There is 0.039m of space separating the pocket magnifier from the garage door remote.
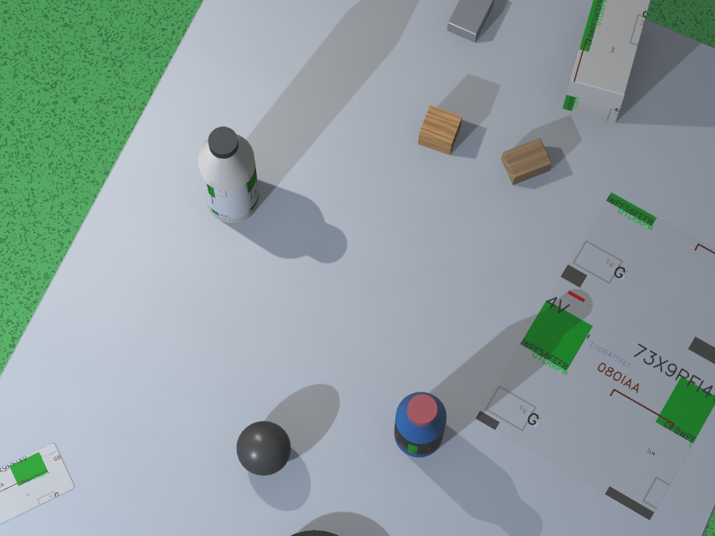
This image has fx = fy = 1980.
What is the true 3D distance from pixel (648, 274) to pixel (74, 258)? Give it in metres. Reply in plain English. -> It comes to 0.62m.
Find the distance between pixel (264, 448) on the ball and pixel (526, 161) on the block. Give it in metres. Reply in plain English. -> About 0.43m apart.
